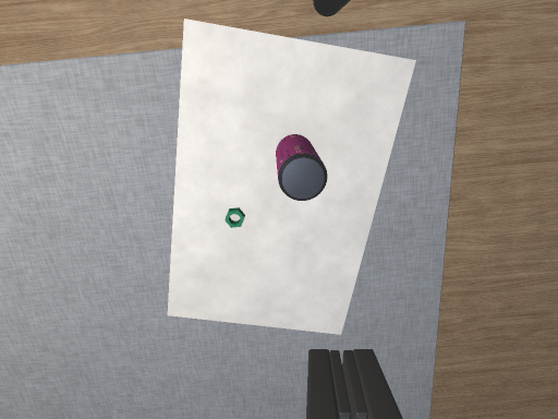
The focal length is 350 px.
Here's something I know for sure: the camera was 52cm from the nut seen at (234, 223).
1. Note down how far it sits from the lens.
52cm
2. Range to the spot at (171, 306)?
57.8cm
